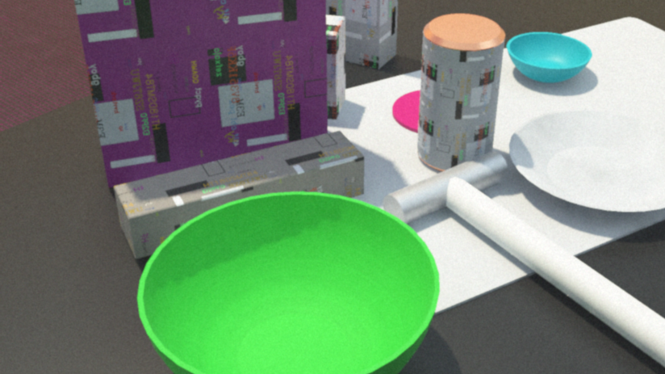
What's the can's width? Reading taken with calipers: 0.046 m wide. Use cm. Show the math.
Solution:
True span = 4.6 cm (as stated)
Answer: 4.6 cm
